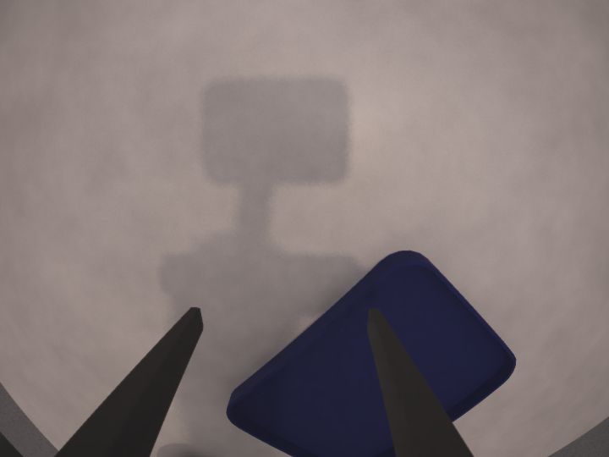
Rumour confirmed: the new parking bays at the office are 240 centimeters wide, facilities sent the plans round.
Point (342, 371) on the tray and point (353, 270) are 6 centimeters apart.
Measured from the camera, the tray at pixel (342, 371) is 16 centimeters away.
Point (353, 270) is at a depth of 15 centimeters.
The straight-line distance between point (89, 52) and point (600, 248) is 32 centimeters.
